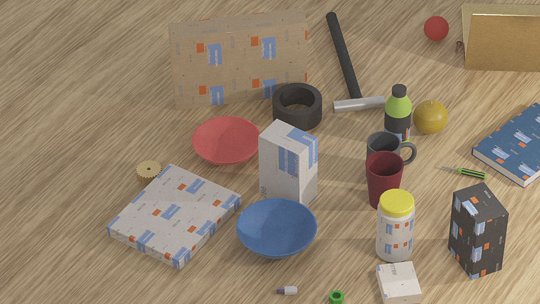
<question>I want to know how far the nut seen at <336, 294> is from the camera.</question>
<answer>2.87 m</answer>
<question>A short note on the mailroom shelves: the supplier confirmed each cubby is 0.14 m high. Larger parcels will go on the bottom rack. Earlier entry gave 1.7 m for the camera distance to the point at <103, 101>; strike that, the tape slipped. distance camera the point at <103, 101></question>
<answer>3.3 m</answer>
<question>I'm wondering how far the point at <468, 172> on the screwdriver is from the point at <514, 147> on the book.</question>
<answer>0.12 m</answer>
